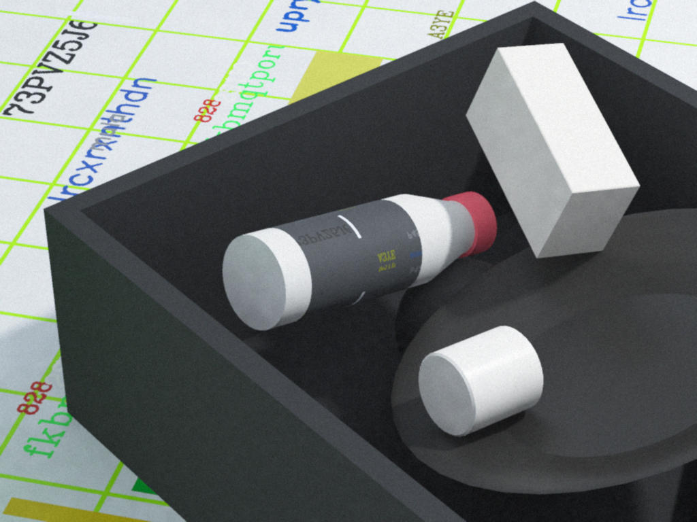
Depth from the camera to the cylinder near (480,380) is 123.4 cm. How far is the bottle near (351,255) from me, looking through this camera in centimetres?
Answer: approximately 130.9 cm
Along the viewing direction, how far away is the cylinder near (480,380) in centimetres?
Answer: 123.4 cm
